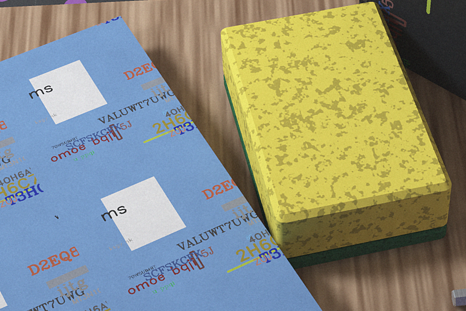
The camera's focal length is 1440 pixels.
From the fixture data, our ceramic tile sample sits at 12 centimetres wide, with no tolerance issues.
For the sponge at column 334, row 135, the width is 6.4 centimetres.
